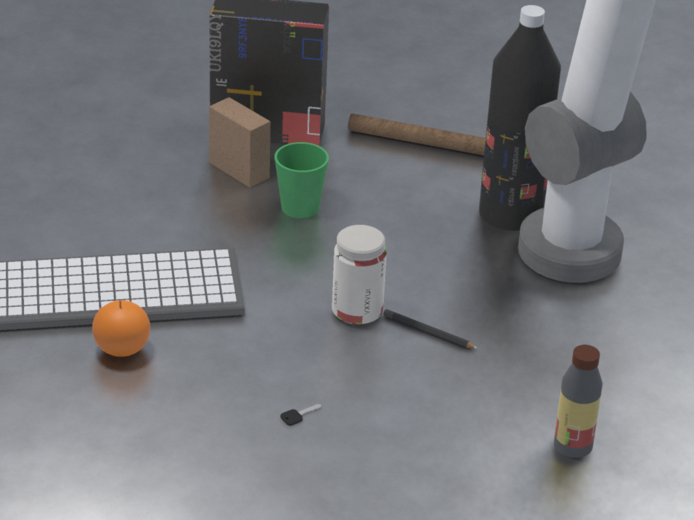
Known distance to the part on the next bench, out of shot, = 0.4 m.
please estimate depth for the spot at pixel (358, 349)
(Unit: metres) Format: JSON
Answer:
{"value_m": 2.3}
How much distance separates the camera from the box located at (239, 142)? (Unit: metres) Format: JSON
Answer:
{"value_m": 2.5}
